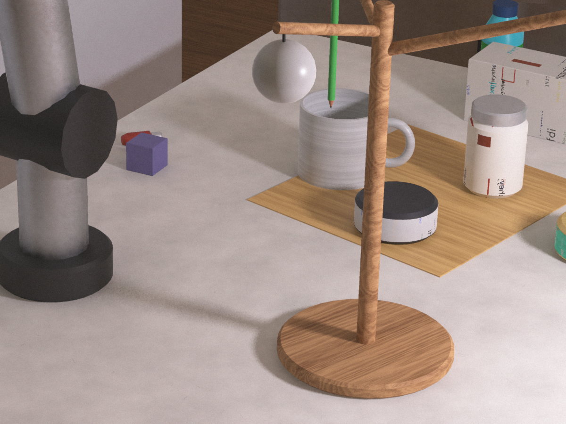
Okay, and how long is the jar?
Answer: 0.4 feet
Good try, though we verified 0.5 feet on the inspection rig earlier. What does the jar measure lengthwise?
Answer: 0.5 feet
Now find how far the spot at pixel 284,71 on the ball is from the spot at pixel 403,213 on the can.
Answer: 1.9 feet
